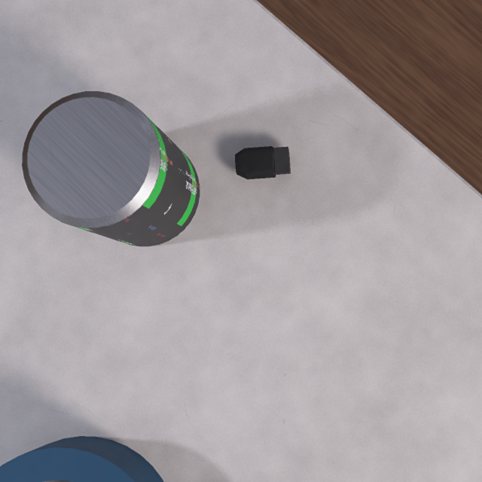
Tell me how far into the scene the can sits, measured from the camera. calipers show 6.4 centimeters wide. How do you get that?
True size = 6.4 cm (from the question)
Opposite edges: (91, 232), (134, 105)
Size in the image = √((134 - 91)² + (232 - 105)²) = 134 px
Focal length ≈ 910 px
Distance from the camera = focal length · true size / size in the image = 910 · 6.4 / 134 = 43.5 cm
